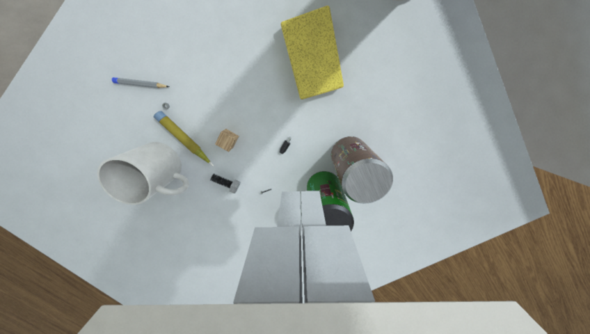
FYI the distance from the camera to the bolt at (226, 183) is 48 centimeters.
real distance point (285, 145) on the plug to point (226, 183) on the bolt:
16.9 centimeters
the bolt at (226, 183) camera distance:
48 centimeters
